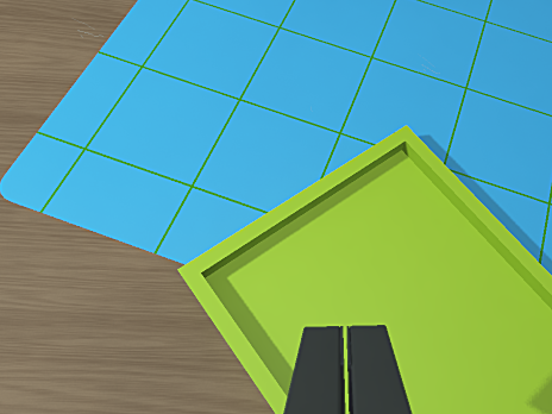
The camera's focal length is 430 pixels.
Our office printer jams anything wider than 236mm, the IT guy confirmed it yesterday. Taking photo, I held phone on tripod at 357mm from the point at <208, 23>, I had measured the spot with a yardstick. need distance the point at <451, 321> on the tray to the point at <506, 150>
137mm
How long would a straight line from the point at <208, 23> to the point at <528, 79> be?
252mm
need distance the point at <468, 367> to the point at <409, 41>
251mm
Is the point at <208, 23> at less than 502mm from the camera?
Yes
